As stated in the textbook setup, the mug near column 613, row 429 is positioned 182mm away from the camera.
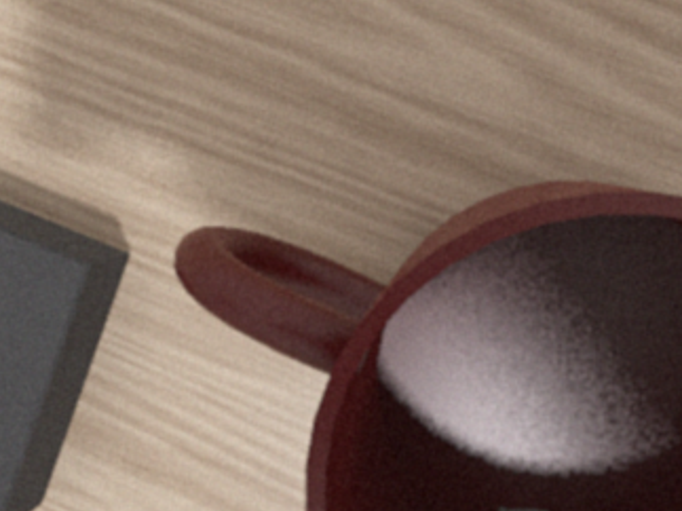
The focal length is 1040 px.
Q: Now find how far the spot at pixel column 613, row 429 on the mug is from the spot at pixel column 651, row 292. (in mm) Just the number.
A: 24
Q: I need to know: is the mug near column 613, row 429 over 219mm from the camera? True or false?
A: False
